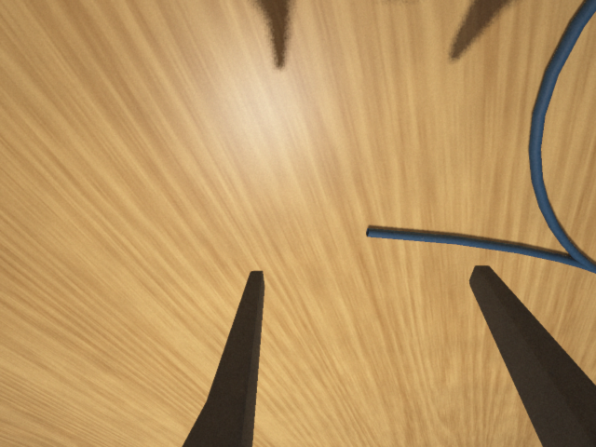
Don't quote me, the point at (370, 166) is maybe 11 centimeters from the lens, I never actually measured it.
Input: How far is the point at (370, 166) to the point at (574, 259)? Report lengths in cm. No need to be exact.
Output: 18 centimeters
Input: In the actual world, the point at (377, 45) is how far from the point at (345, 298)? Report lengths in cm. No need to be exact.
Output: 19 centimeters
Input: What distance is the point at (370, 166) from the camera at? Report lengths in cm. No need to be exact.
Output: 21 centimeters
